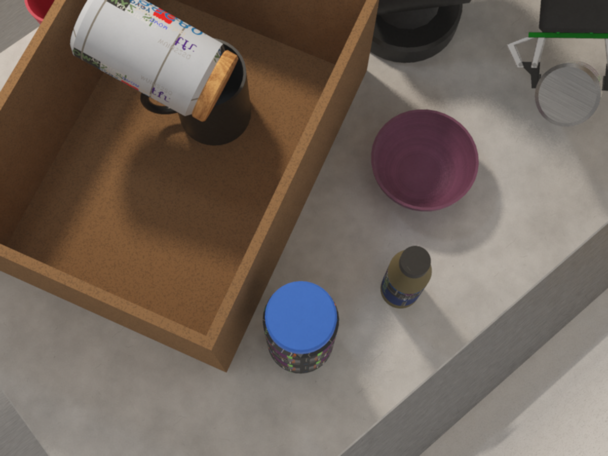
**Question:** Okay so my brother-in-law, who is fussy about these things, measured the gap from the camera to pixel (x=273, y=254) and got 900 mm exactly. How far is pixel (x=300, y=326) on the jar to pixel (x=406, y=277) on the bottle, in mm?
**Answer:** 126

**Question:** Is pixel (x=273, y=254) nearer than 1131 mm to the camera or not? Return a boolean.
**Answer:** True

